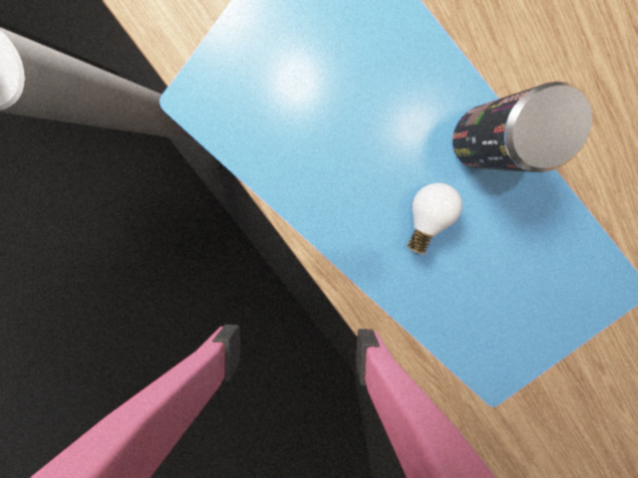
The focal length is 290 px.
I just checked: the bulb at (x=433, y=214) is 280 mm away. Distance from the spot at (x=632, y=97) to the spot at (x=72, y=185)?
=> 785 mm
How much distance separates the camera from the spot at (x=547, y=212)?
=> 325 mm
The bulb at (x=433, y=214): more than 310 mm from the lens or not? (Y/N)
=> N
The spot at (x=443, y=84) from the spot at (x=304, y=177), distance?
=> 169 mm
